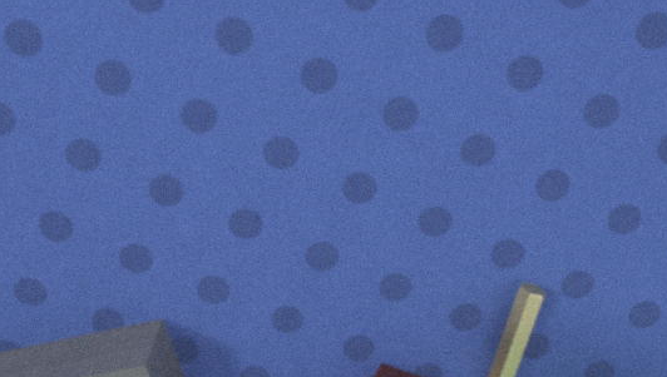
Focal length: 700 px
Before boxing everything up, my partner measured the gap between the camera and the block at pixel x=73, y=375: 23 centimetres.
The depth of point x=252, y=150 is 22.4 centimetres.
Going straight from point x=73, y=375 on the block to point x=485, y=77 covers 16.3 centimetres.
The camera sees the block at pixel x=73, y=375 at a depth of 23 centimetres.
